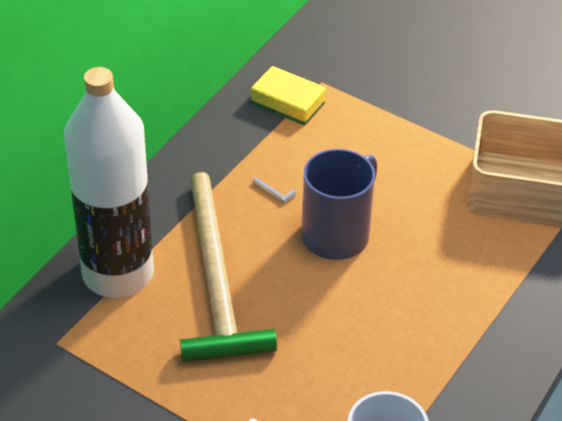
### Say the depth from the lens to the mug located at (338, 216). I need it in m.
1.65

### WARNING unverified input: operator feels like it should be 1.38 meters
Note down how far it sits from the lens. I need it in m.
1.65

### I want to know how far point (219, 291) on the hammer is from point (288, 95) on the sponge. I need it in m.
0.36

